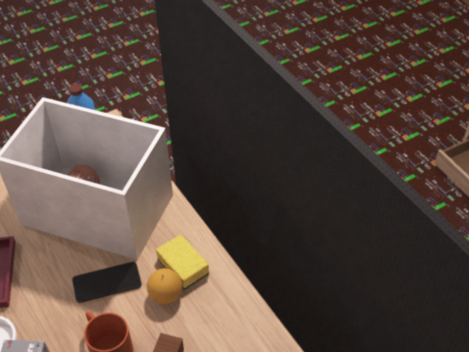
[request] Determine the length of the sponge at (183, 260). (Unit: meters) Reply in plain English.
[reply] That's around 0.11 metres.
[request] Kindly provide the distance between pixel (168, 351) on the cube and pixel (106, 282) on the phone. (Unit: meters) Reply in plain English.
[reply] Approximately 0.24 metres.
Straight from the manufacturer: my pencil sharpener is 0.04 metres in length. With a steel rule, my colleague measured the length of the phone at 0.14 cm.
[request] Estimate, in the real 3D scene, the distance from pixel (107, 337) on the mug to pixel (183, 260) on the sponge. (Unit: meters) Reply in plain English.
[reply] I get 0.22 metres.
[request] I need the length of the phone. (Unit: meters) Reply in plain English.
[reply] About 0.14 metres, going by the photo. Is 0.14 cm a typo?
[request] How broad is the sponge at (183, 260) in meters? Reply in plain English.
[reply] roughly 0.07 metres
